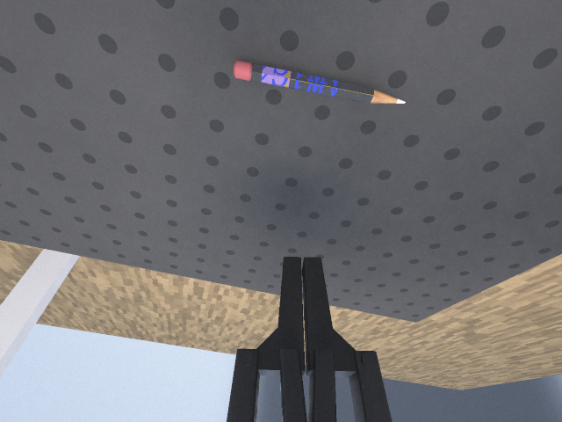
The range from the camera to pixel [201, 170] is 195 mm.
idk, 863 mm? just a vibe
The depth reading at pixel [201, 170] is 195 mm.
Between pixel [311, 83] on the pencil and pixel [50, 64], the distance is 141 mm.
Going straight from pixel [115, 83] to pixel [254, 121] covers 79 mm.
